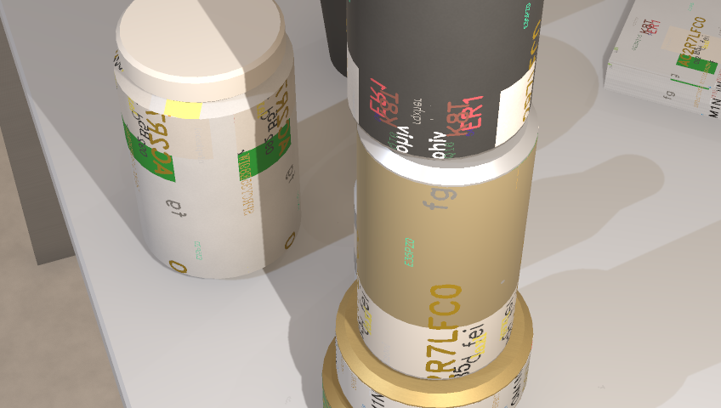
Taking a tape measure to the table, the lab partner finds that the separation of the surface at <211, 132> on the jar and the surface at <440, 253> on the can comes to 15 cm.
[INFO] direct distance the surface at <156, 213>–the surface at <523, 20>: 27 cm
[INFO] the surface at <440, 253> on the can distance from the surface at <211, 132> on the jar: 15 cm
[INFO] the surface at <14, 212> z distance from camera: 186 cm
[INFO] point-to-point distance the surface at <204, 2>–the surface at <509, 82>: 21 cm
